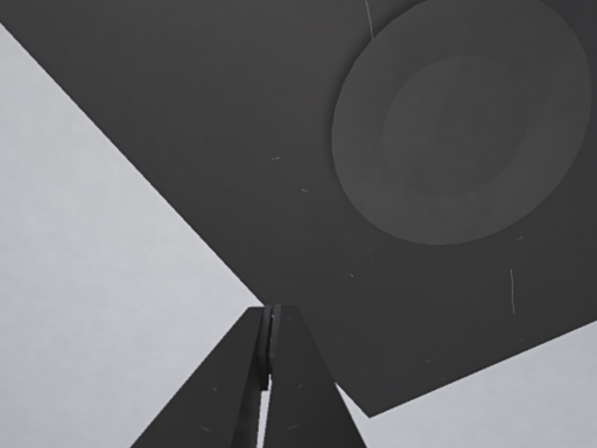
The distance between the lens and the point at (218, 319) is 175.8 centimetres.
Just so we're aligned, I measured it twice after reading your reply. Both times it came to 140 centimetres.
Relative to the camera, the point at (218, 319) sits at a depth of 140 centimetres.
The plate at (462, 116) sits 30.2 centimetres from the camera.
